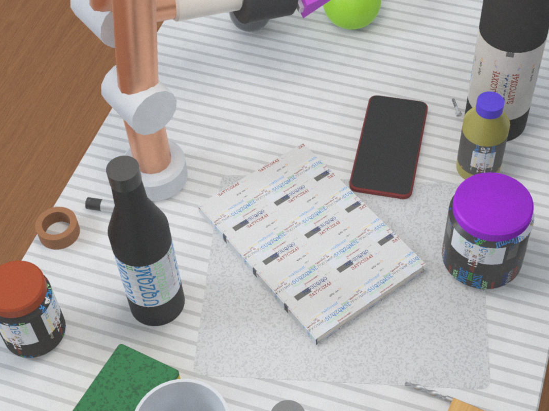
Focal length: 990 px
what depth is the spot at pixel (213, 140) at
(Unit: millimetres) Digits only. 1221
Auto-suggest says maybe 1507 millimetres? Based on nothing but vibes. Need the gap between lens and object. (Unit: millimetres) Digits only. 1221
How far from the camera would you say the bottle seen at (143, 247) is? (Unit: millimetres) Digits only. 952
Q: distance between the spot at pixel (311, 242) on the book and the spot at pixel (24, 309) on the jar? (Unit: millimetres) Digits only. 320
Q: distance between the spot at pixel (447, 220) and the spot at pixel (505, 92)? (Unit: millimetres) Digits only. 189
